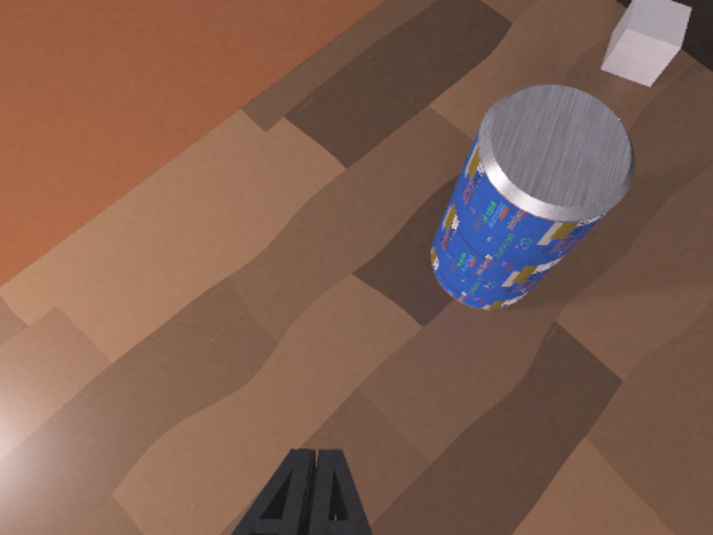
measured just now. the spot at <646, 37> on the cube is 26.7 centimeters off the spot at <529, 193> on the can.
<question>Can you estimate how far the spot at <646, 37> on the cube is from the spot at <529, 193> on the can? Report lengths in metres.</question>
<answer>0.267 metres</answer>
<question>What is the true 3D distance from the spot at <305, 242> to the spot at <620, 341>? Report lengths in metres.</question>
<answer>around 0.236 metres</answer>
